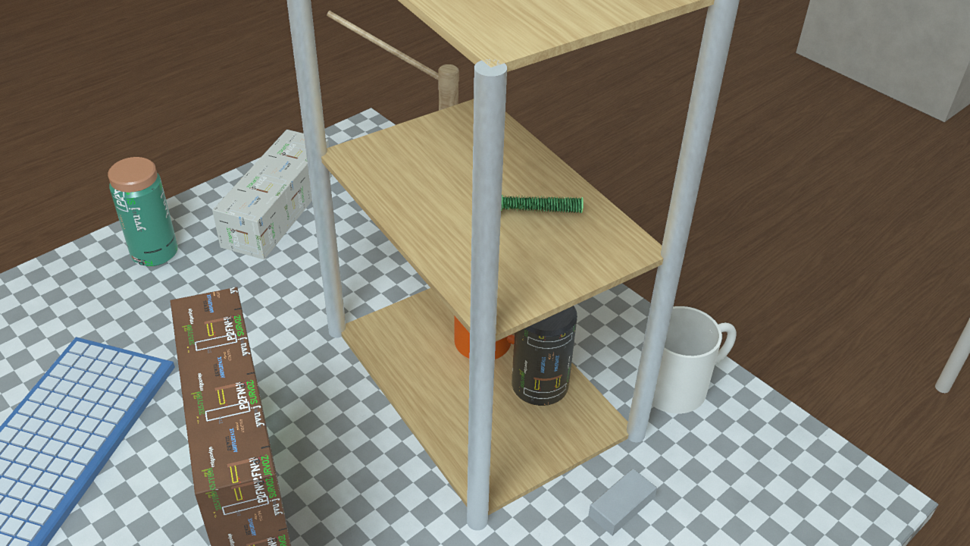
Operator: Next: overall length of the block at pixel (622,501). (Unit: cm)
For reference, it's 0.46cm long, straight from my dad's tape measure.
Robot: I think there's been a mix-up: it looks like 7.1cm, not 0.46cm.
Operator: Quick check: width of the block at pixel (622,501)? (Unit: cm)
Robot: 3.7cm.
